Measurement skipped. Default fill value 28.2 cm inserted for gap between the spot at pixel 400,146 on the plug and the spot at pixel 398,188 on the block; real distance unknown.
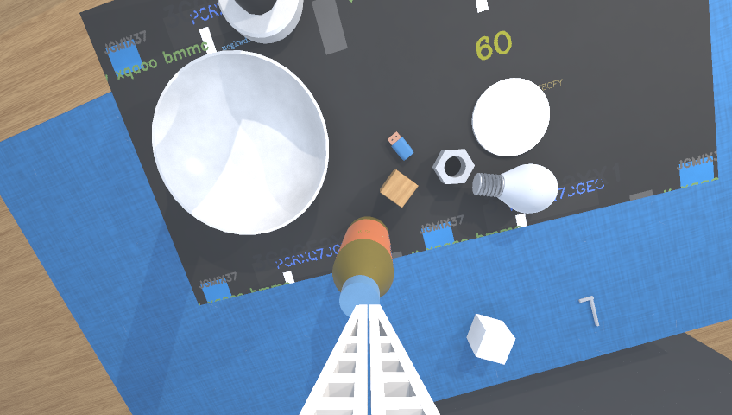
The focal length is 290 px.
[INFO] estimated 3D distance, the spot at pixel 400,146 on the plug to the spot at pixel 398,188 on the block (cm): 5.1
